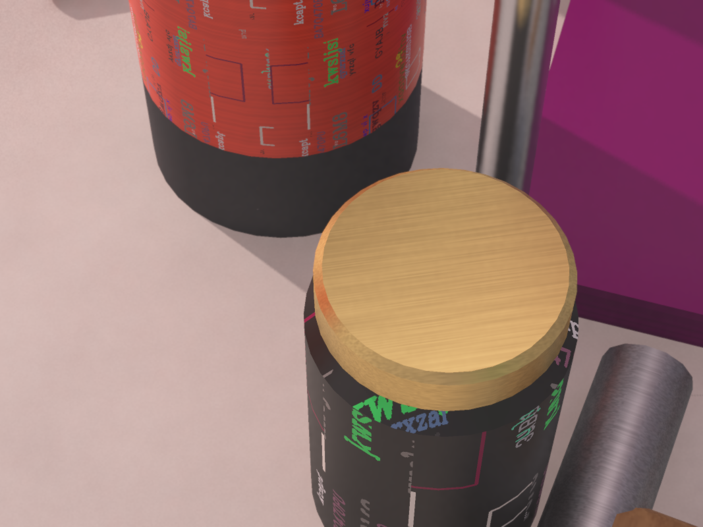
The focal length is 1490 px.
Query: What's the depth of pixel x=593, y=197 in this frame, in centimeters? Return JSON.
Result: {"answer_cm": 46}
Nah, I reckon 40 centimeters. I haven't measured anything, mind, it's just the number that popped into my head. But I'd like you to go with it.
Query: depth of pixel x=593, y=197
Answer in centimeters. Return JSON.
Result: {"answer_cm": 46}
